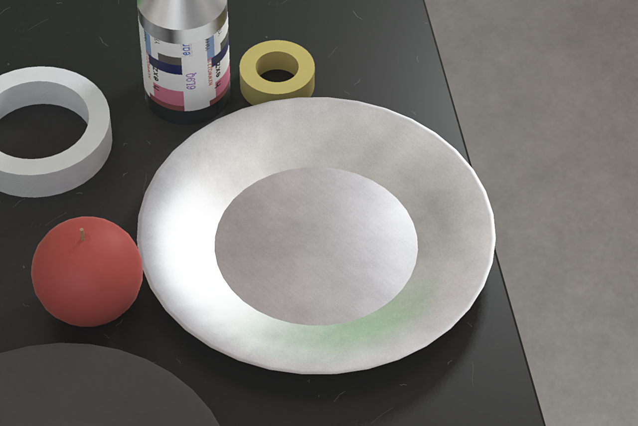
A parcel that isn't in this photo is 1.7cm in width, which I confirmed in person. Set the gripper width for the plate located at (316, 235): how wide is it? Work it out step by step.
Distance from the camera ≈ 125.8 cm
Endpoints: (137, 235), (495, 235)
Size in pixels = 495 − 137 = 358 px
Focal length ≈ 1850 px
Real size = distance from the camera × size in pixels ÷ focal length = 125.8 × 358 ÷ 1850 = 24.3 cm
